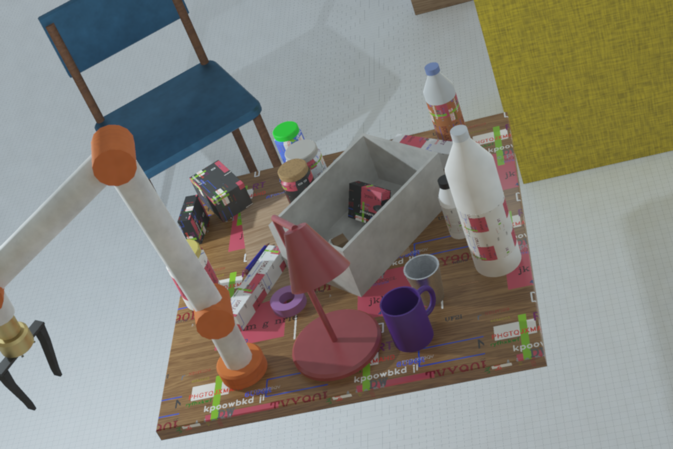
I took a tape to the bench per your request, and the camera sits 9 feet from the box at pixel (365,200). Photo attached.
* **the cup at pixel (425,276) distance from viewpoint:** 8 feet
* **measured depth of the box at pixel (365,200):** 9 feet
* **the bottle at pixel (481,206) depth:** 8 feet
